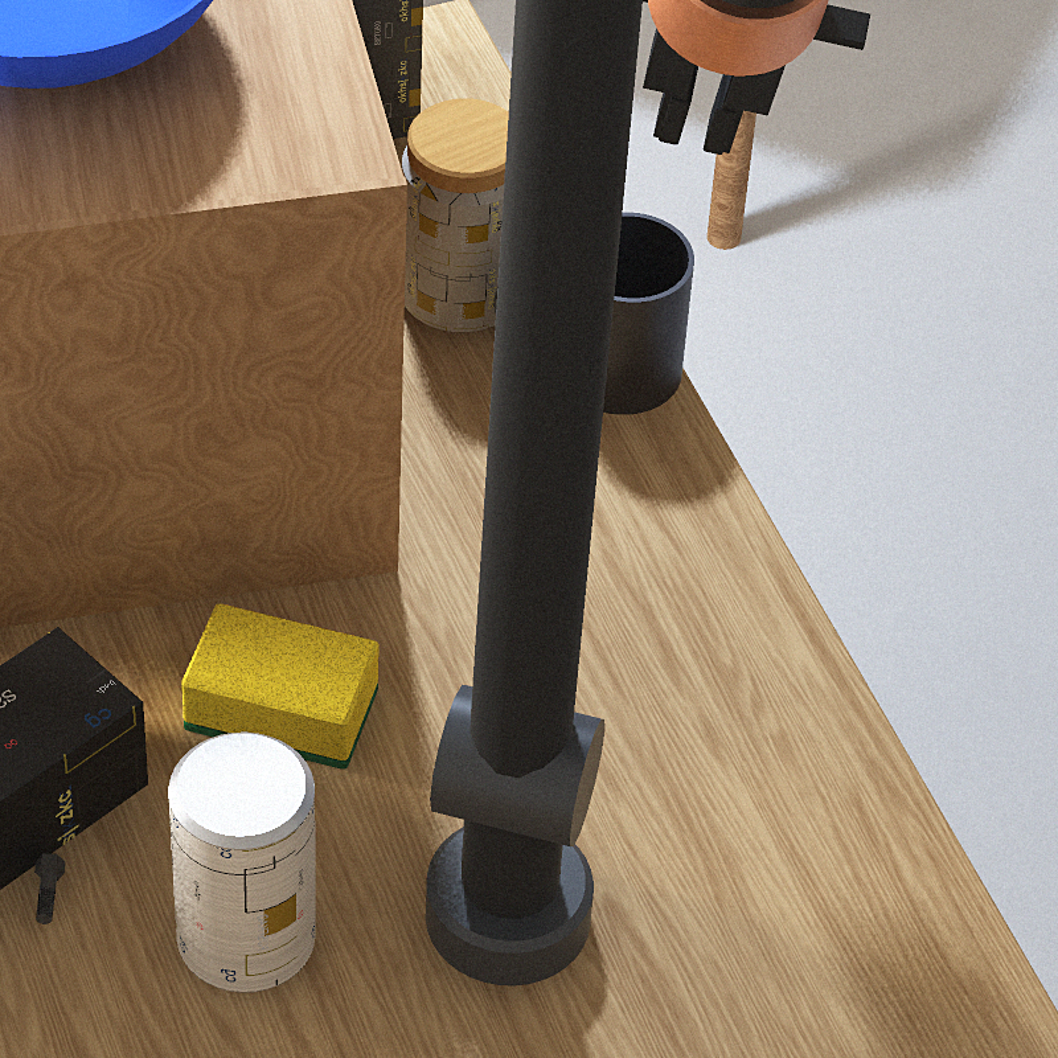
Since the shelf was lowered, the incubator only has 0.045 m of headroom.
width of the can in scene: 0.06 m
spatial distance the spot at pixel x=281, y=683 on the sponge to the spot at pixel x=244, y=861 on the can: 0.17 m
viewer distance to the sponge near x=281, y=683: 1.72 m
